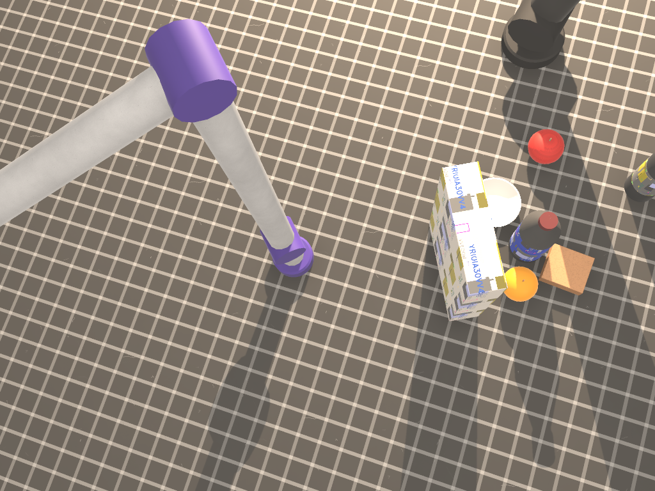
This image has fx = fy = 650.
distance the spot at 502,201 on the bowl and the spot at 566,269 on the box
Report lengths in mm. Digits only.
180
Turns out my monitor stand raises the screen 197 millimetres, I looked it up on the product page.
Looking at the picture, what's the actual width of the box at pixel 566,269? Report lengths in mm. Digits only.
82
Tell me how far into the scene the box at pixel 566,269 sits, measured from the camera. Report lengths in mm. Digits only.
1224
